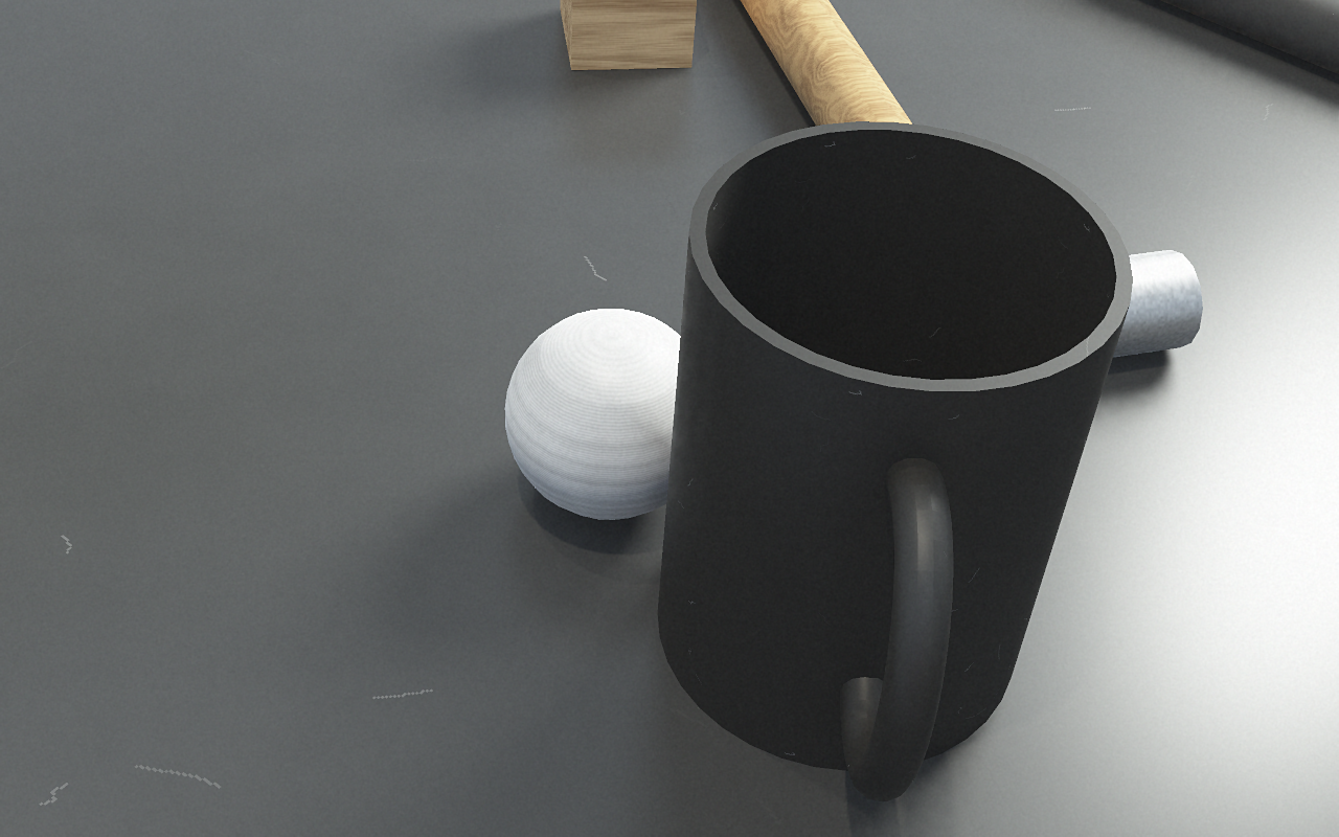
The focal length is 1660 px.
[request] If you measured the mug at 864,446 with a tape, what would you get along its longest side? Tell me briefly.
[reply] Around 134 mm long.
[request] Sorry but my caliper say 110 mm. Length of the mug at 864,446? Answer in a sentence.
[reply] It's 110 mm, as stated.
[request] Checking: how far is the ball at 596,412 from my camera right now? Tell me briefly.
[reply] 301 mm.
